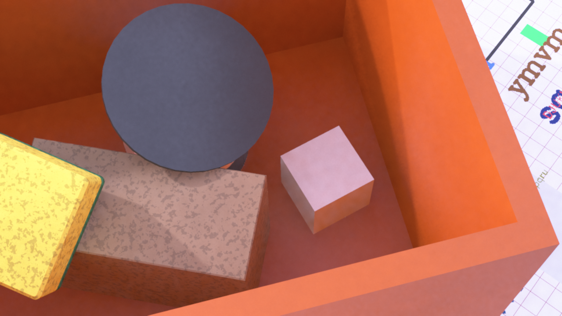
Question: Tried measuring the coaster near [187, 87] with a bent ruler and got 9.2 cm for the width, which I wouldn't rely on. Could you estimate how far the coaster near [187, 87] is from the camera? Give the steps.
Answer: Physical size ≈ 10.2 cm
Edges: (127, 25), (247, 150)
Apparent size = √((247 − 127)² + (150 − 25)²) = 173 px
Focal length ≈ 920 px
Depth = focal length × physical size / apparent size = 920 × 10.2 / 173 = 54.2 cm
